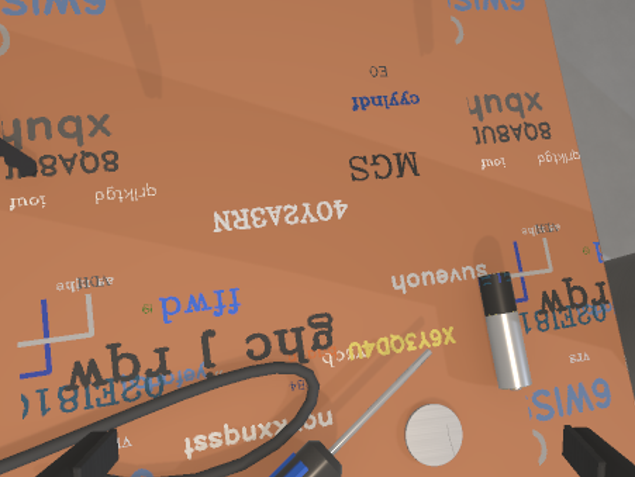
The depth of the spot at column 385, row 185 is 9.9 inches.
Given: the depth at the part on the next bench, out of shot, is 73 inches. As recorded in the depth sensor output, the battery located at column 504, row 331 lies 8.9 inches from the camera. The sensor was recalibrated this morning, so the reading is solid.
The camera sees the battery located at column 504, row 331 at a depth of 8.9 inches.
